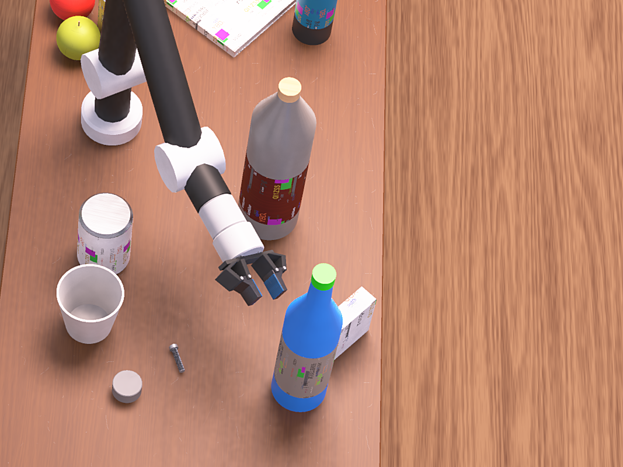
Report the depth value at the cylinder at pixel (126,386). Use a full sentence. The depth of the cylinder at pixel (126,386) is 9.7 feet.
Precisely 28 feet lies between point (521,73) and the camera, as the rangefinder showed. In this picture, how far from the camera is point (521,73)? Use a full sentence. Relative to the camera, point (521,73) sits at a depth of 28 feet.
